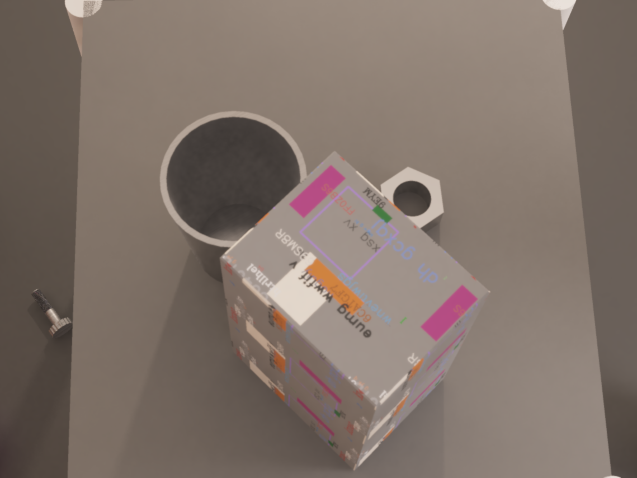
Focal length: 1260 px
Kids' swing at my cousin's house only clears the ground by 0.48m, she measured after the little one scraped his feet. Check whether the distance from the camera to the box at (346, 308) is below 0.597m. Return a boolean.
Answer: true
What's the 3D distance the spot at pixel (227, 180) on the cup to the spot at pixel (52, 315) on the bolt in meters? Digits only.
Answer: 0.358
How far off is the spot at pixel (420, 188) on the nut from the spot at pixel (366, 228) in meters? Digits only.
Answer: 0.169
